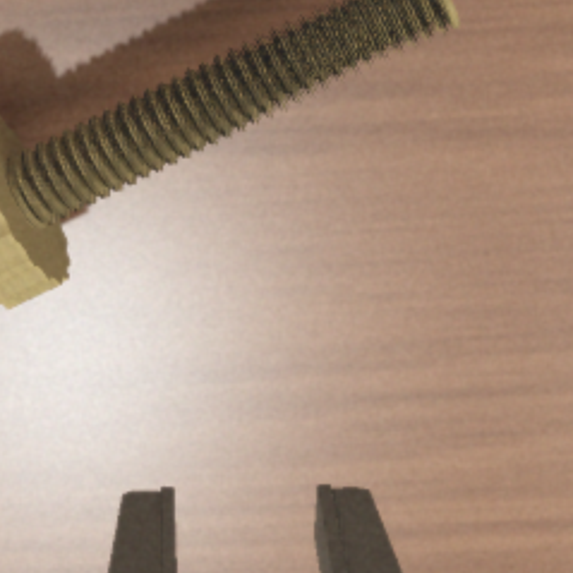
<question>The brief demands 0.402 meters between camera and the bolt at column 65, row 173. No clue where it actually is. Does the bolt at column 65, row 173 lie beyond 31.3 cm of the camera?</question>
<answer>No</answer>
